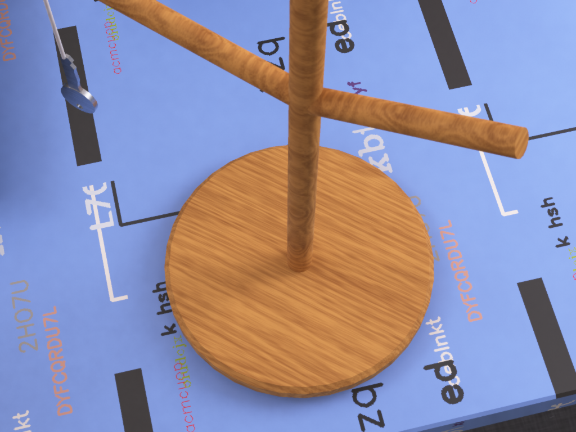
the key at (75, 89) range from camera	22.7 in
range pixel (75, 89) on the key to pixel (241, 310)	5.9 in
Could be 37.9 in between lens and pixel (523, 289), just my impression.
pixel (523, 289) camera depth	25 in
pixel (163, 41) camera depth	27.7 in
